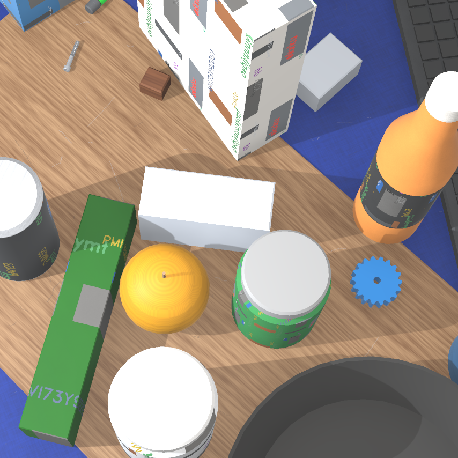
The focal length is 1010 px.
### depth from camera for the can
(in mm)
I'd say 760 millimeters.

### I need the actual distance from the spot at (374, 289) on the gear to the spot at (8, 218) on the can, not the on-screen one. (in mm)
I get 314 millimeters.

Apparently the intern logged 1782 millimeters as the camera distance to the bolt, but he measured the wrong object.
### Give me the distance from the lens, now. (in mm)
Somewhere near 938 millimeters.

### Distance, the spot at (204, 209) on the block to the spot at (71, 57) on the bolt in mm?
That's roughly 219 millimeters.

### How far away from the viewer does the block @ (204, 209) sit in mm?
Maybe 825 millimeters.

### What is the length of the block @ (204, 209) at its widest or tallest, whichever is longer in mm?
About 107 millimeters.

